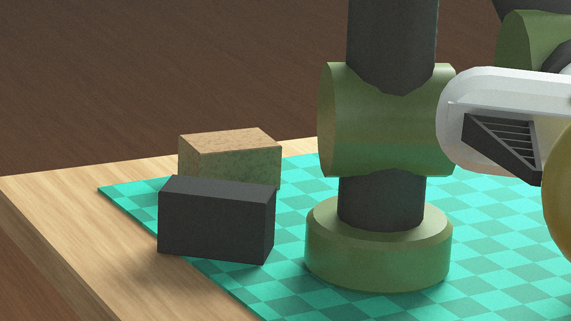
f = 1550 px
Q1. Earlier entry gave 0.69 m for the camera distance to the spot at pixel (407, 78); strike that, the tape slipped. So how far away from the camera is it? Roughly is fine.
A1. 0.91 m

